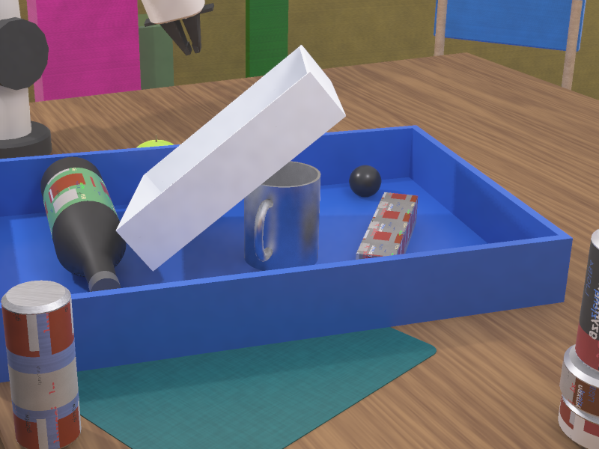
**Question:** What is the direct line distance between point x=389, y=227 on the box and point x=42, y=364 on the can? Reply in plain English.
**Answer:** The distance from point x=389, y=227 on the box to point x=42, y=364 on the can is 494 millimeters.

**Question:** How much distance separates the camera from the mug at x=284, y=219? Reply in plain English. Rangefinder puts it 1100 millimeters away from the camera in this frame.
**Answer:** Seen from the camera, the mug at x=284, y=219 lies at a depth of 1100 millimeters.

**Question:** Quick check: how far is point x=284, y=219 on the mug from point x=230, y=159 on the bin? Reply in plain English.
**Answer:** Going straight from point x=284, y=219 on the mug to point x=230, y=159 on the bin covers 129 millimeters.

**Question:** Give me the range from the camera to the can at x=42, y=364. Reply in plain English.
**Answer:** In camera coordinates, the can at x=42, y=364 has a depth of 784 millimeters.

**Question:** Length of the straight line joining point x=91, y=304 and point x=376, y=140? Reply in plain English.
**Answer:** Between point x=91, y=304 and point x=376, y=140, the distance is 581 millimeters.

